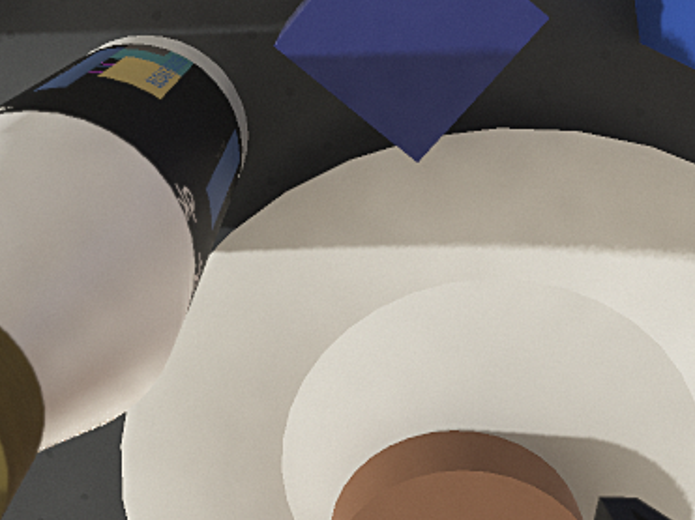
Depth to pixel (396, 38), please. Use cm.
18.9 cm.
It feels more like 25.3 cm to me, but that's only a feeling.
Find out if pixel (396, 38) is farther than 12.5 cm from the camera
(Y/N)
Y.
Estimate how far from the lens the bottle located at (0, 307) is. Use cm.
11 cm.
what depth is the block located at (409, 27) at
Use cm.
18.8 cm.
